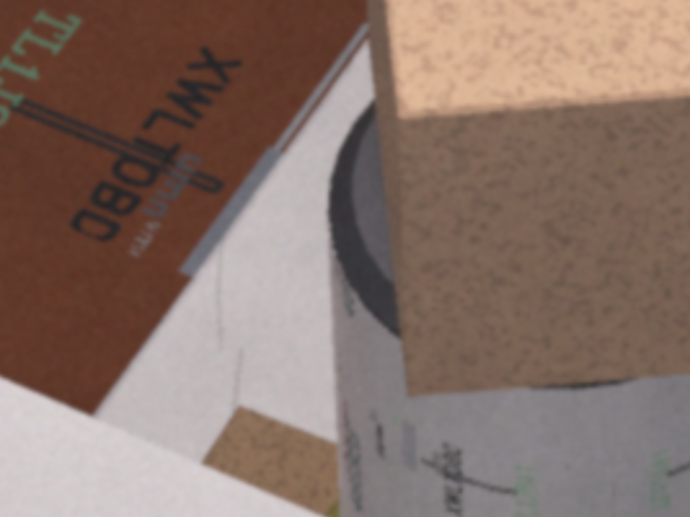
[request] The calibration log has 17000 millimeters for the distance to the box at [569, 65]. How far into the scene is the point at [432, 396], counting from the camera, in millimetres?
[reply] About 1011 millimeters.
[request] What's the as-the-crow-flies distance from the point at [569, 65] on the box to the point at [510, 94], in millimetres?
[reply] About 10 millimeters.
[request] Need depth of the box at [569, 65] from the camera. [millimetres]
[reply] About 945 millimeters, going by the photo. Is 17000 millimeters a typo?
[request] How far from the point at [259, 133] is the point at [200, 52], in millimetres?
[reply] About 43 millimeters.
